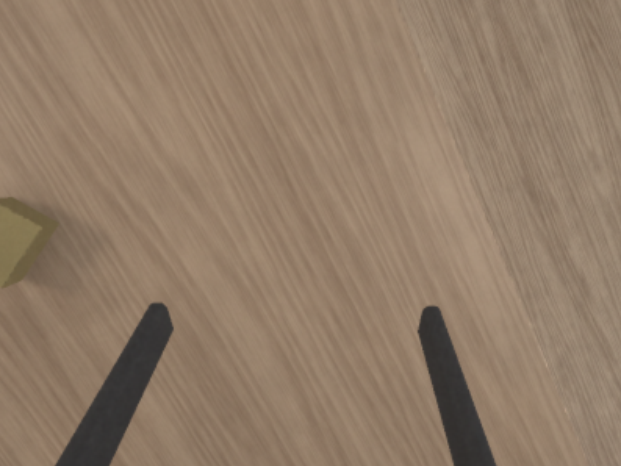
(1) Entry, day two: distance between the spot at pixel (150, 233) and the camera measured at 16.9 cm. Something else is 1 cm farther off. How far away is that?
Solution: Going by the figure you gave, it's 17.9 cm.
